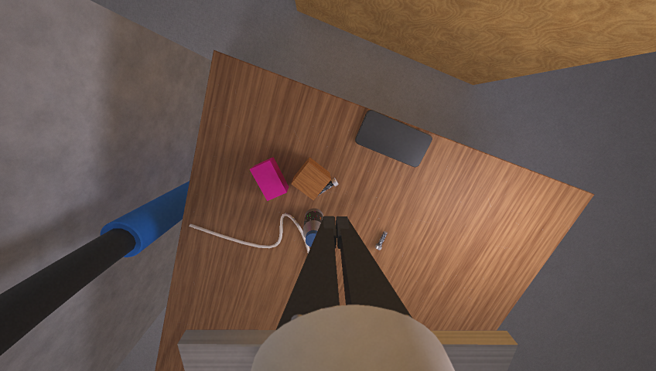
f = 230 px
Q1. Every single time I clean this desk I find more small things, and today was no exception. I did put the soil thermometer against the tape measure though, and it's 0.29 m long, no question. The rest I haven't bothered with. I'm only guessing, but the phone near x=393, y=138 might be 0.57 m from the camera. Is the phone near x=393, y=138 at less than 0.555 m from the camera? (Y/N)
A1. Y

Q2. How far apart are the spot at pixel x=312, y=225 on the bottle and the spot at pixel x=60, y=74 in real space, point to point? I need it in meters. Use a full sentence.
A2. The distance from the spot at pixel x=312, y=225 on the bottle to the spot at pixel x=60, y=74 is 0.556 m.

